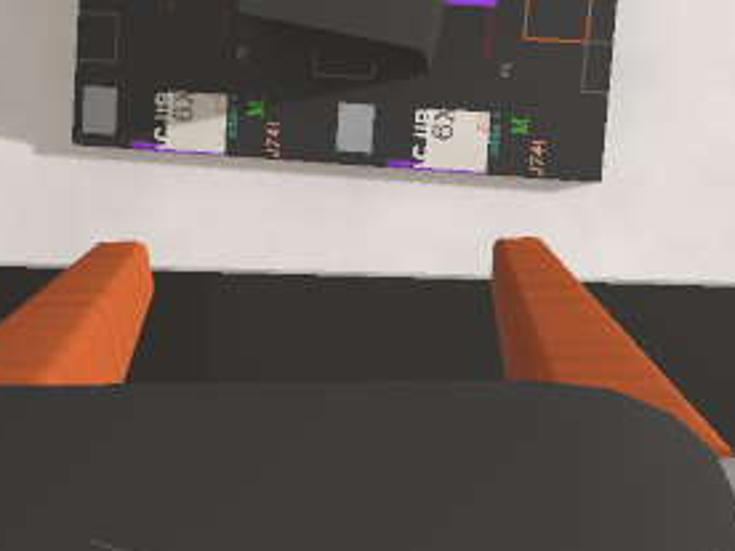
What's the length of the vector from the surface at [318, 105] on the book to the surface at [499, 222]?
8.6 centimetres
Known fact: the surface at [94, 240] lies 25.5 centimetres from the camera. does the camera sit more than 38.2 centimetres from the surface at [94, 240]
no
